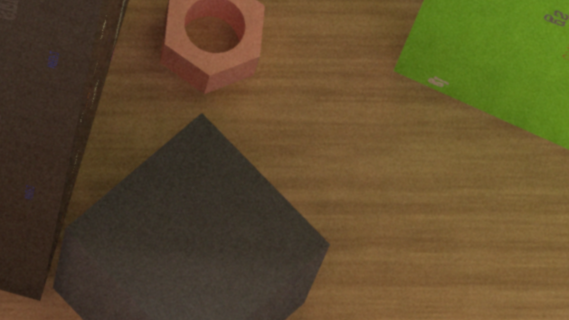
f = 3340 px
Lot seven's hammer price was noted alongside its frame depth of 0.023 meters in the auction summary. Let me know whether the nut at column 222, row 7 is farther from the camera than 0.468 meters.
Yep.
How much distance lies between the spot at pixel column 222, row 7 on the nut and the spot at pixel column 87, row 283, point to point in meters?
0.072
